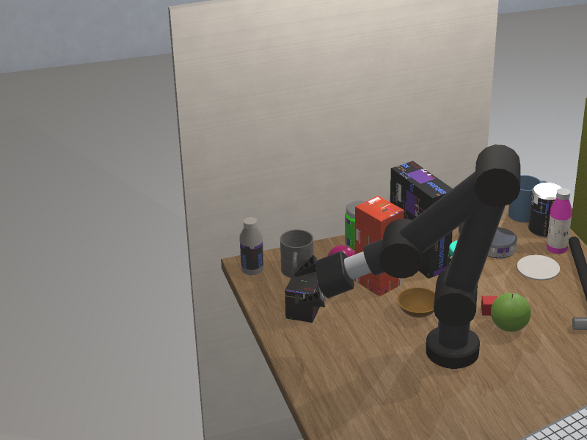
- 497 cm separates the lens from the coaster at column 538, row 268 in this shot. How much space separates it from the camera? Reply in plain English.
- It's 497 cm away.
